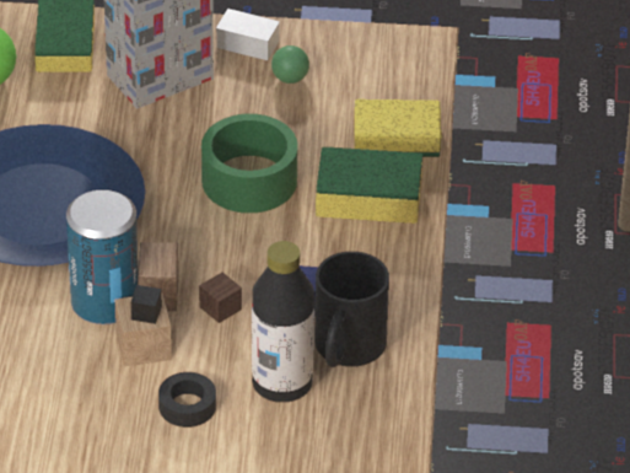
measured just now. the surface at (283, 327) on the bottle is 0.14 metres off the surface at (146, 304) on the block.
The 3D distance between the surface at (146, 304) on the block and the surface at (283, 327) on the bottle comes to 0.14 metres.
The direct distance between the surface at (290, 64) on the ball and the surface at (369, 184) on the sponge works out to 0.2 metres.
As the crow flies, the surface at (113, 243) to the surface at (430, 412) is 0.33 metres.
